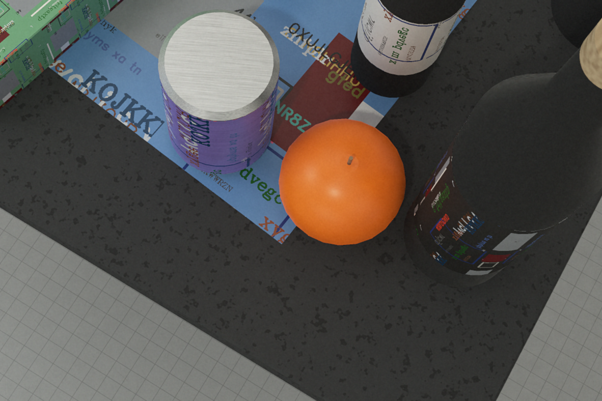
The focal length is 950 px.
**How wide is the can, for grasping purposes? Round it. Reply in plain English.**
It's about 0.07 metres across.

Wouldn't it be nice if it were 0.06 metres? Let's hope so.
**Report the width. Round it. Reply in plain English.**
Around 0.07 metres, I'd say.

